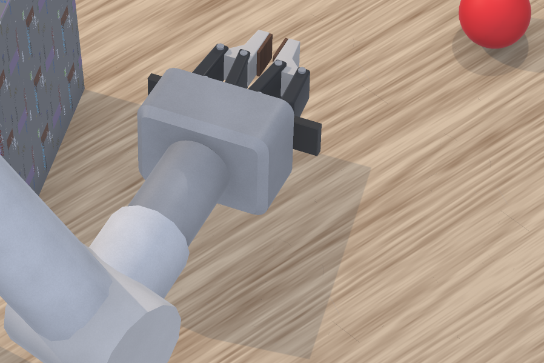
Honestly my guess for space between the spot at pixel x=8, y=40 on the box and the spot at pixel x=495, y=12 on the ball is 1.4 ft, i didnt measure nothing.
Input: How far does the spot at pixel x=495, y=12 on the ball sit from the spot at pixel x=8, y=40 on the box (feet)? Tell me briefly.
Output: Around 1.3 ft.
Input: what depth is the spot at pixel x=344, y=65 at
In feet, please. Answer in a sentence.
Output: It's roughly 6.6 ft from the lens.
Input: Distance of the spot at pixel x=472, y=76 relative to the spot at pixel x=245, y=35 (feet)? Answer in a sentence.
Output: It's about 0.6 ft.
